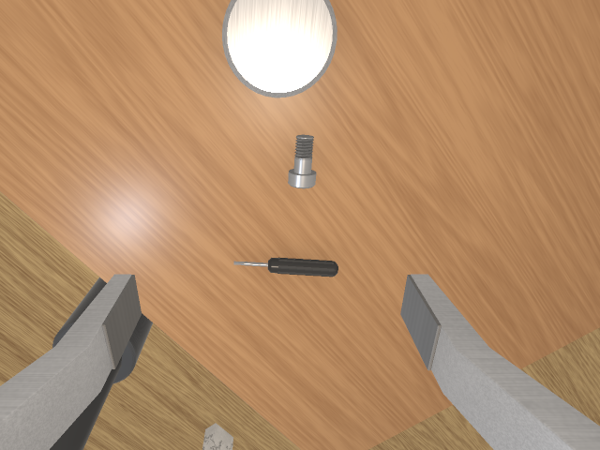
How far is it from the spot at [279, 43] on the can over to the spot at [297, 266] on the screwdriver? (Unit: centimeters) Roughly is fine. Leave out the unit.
20

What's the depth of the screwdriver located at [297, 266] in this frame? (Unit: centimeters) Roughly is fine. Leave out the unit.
38

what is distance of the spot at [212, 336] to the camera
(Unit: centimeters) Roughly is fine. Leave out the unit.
42

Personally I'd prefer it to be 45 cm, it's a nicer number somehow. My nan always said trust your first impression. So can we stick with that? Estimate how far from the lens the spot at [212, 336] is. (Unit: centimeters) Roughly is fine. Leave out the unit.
42

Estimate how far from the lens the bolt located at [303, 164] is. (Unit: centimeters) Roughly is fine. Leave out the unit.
33

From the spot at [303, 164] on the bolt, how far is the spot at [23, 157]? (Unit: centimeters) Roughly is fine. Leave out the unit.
25

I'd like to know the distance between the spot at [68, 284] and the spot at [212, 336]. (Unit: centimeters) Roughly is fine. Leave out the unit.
103

